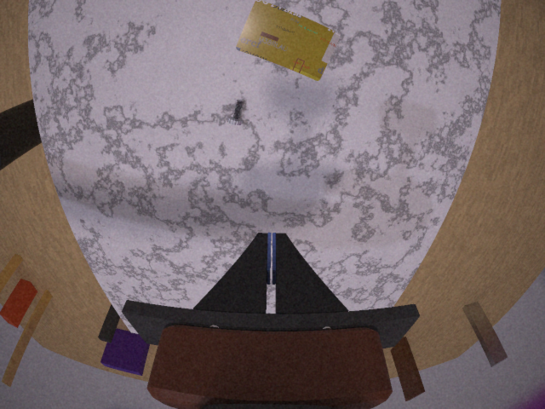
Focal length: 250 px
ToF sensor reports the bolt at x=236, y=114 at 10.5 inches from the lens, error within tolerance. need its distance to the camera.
The camera is 10.5 inches from the bolt at x=236, y=114.

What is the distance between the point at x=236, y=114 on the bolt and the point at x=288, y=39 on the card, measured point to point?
It comes to 4.1 inches.

